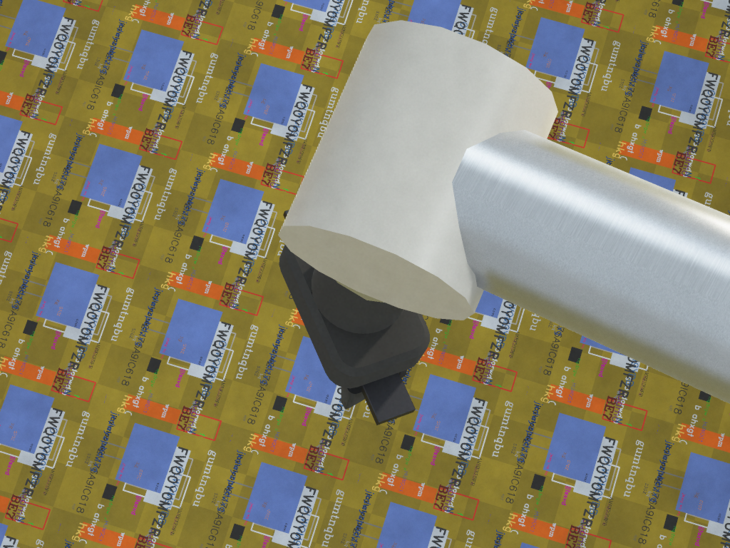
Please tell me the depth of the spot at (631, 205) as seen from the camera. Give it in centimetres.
Close to 76.3 centimeters.
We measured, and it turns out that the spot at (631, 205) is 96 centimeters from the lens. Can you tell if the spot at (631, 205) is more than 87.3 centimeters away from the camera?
Yes.
